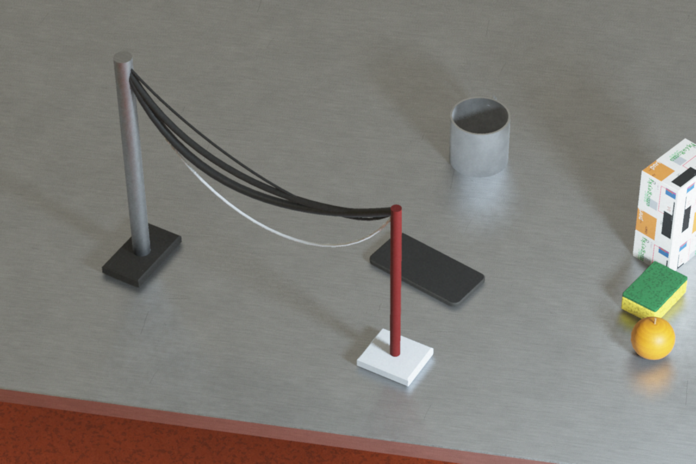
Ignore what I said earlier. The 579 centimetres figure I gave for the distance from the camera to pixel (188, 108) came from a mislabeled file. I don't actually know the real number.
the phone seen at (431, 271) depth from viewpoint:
319 centimetres
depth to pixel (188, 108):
348 centimetres
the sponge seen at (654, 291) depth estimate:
312 centimetres
